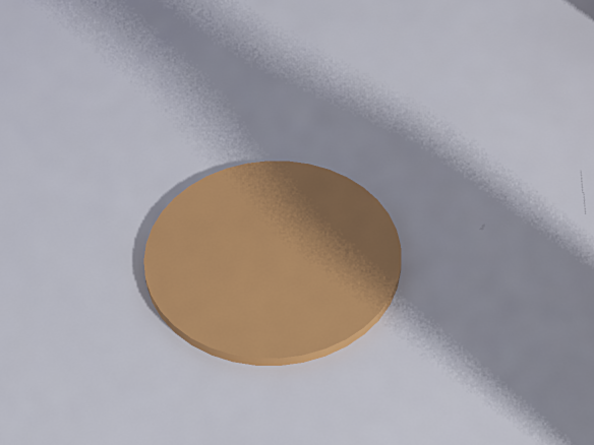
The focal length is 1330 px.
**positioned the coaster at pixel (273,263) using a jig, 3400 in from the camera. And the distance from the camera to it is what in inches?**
I think there's been a mix-up: it looks like 17.4 in, not 3400 in.

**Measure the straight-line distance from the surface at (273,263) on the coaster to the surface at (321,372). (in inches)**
Roughly 1.7 in

